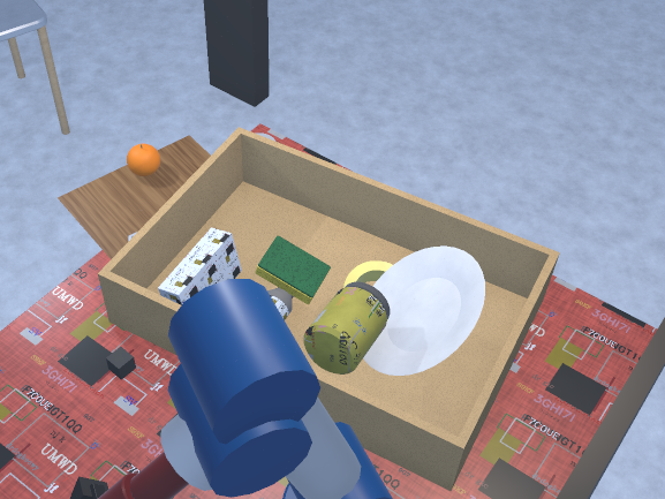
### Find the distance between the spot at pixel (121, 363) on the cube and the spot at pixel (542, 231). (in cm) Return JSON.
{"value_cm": 179}

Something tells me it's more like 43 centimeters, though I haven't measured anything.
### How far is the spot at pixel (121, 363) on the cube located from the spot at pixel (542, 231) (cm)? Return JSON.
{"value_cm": 179}

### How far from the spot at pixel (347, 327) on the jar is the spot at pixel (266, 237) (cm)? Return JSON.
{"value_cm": 37.5}

